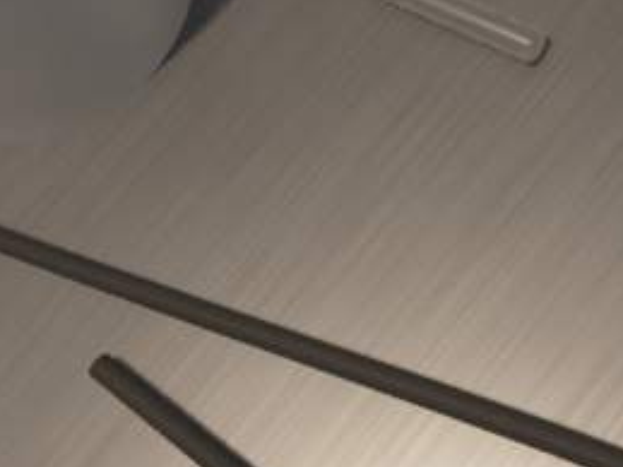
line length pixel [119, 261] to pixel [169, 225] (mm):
16
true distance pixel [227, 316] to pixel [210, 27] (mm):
83
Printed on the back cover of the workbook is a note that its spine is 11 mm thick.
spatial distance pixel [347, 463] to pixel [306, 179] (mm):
69
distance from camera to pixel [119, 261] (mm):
277
